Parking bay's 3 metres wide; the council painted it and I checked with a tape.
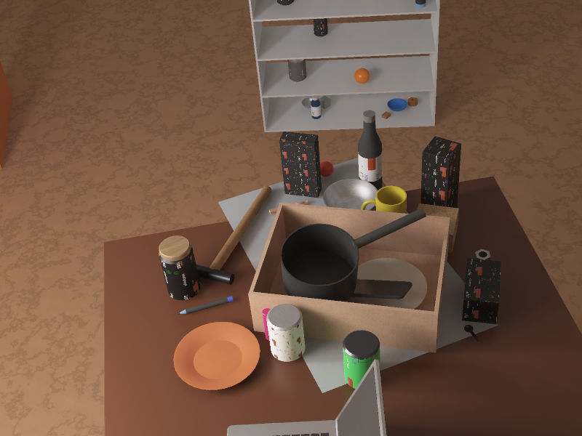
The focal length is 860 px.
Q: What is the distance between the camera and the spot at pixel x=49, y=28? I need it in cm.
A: It's about 497 cm away.
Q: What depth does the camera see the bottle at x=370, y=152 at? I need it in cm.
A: Roughly 214 cm from the viewpoint.
